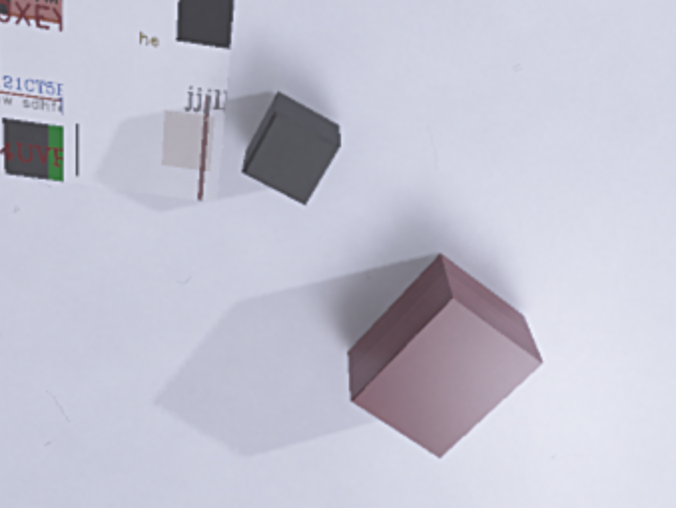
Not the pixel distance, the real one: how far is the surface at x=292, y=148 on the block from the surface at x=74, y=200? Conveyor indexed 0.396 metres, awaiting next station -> 0.089 metres
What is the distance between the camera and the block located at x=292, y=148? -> 0.286 metres
